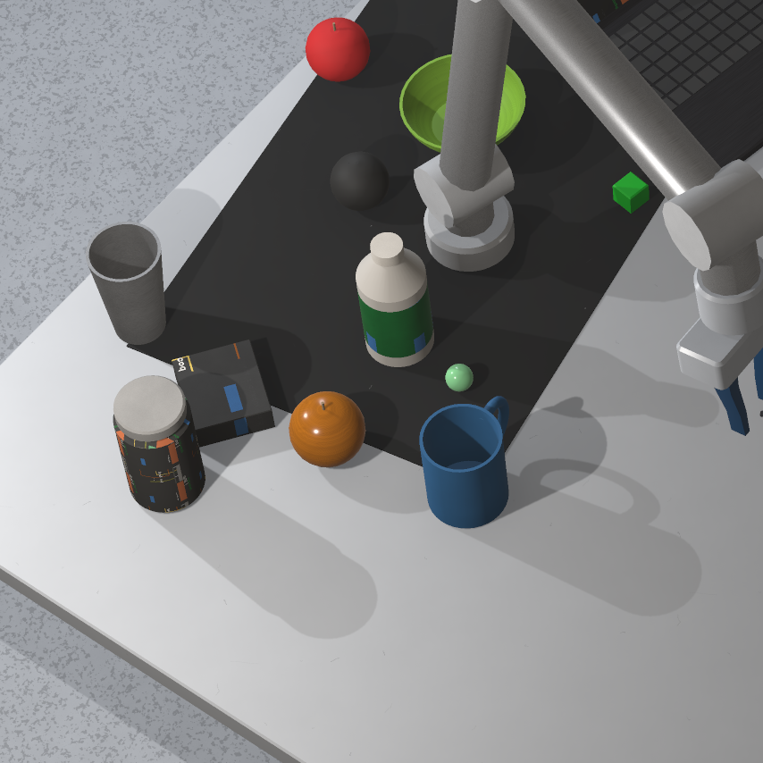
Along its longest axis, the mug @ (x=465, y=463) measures 11 centimetres.
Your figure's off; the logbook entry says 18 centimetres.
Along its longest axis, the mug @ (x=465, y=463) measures 18 centimetres.
